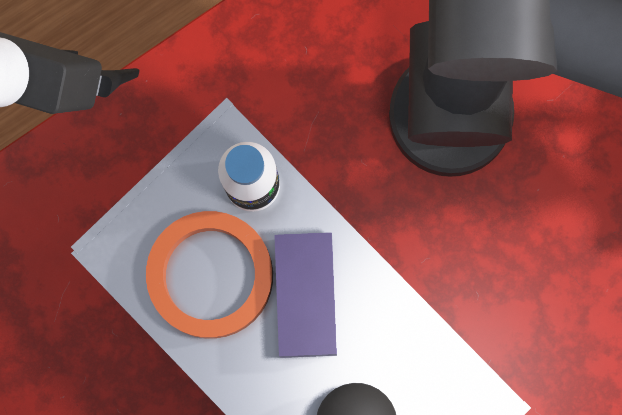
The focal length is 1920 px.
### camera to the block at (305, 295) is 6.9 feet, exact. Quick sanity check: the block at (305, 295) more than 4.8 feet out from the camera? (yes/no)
yes

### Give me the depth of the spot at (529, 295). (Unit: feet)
8.4

